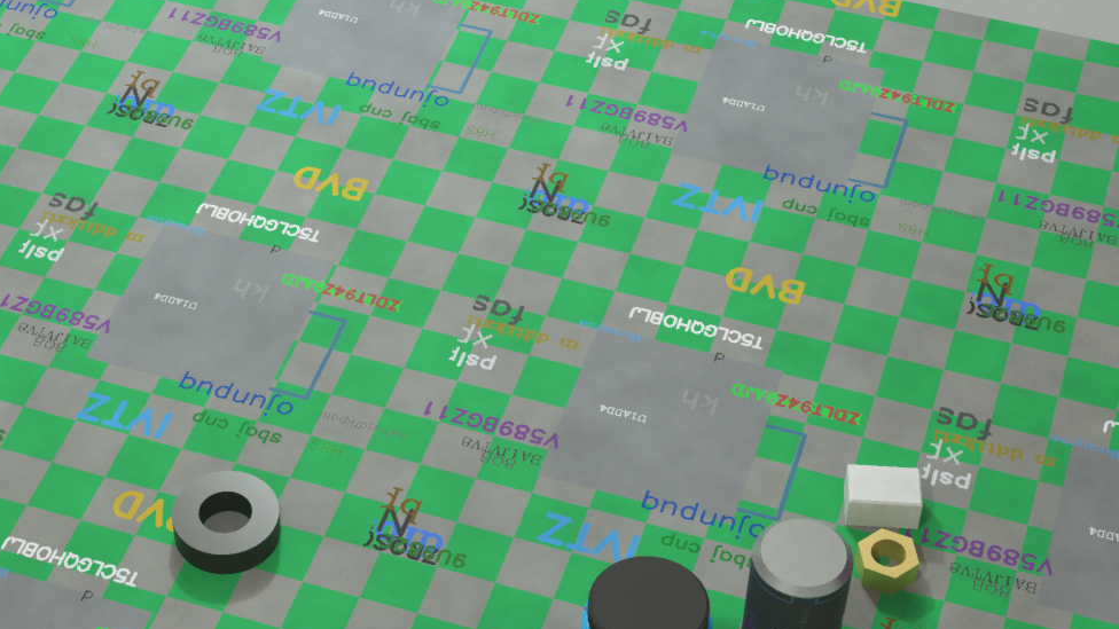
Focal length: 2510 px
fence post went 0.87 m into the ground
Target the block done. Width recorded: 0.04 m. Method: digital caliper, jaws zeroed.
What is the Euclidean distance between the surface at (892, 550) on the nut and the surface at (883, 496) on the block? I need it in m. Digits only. 0.03
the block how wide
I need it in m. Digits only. 0.04
